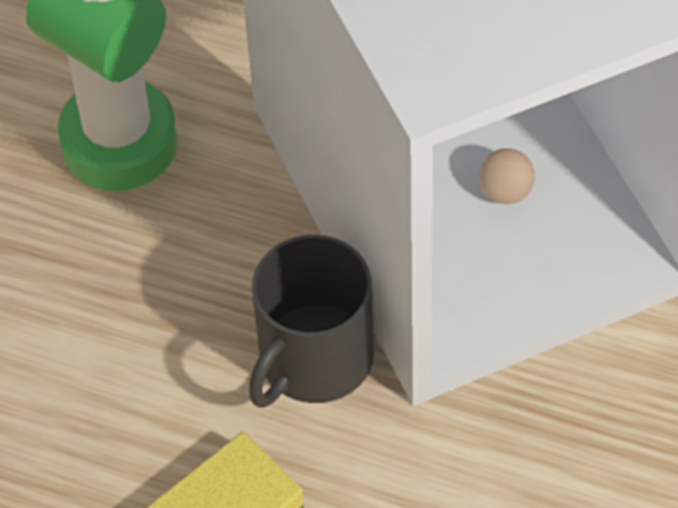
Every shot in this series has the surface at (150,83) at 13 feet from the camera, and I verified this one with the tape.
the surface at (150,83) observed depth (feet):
13
